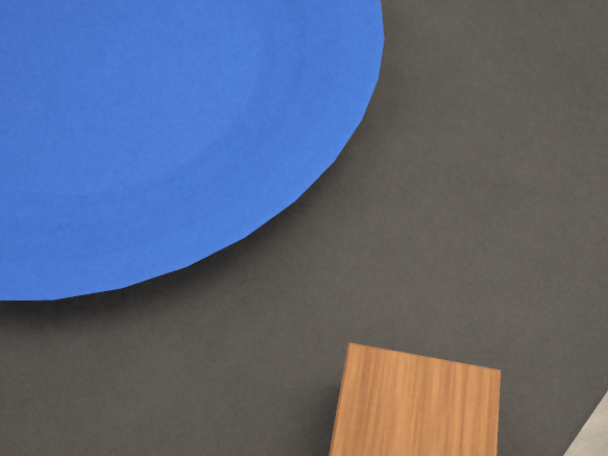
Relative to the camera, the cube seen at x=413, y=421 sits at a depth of 0.167m.
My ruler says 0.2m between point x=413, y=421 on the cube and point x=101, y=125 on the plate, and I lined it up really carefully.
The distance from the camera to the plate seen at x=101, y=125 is 0.294m.
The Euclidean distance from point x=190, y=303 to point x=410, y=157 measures 0.12m.
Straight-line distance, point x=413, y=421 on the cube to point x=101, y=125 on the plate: 0.2m.
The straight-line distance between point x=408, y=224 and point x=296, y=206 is 0.05m.
